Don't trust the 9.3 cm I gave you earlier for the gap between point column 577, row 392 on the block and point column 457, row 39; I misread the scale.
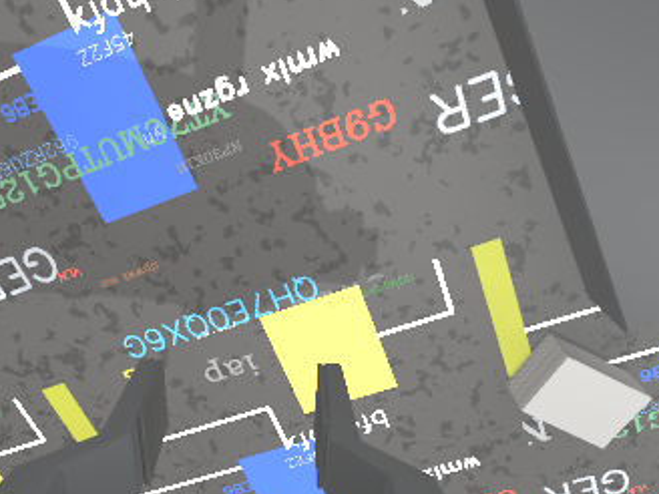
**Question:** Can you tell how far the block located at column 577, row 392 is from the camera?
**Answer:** Estimated at 20.2 cm.

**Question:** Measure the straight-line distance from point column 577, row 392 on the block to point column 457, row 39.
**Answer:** I get 13.6 cm.

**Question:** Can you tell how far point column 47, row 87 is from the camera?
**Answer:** Its depth is about 16 cm.

